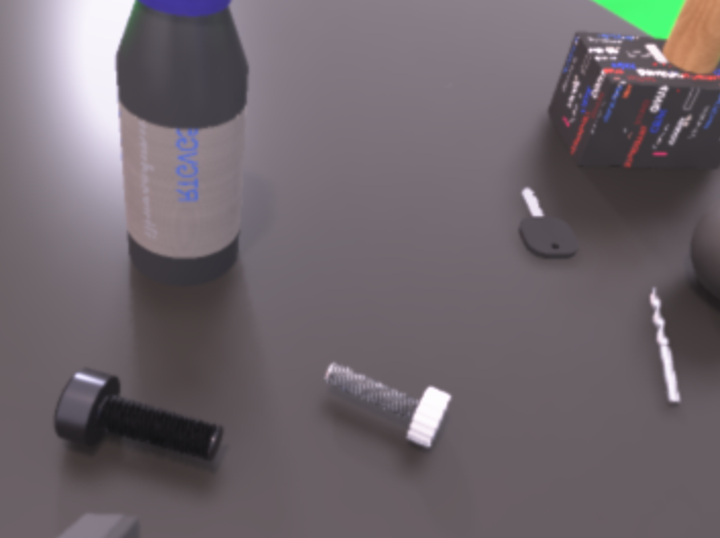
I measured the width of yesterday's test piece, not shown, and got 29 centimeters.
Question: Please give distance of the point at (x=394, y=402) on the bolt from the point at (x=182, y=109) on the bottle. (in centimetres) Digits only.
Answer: 12

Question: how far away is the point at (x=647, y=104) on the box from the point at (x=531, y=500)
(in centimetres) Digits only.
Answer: 22

